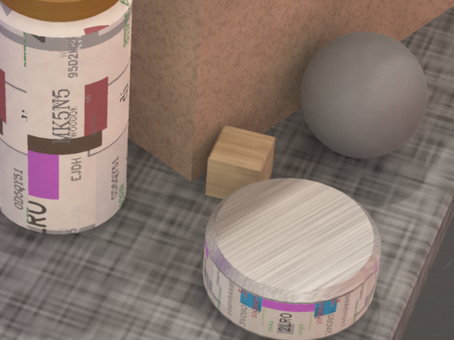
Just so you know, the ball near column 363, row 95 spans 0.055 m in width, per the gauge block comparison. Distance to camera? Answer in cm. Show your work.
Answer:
Physical size ≈ 5.5 cm (your figure)
Edges: (319, 139), (408, 50)
Size in the image = √((408 - 319)² + (139 - 50)²) = 126 px
Focal length ≈ 1850 px
Distance = focal length × physical size / size in the image = 1850 × 5.5 / 126 = 80.8 cm
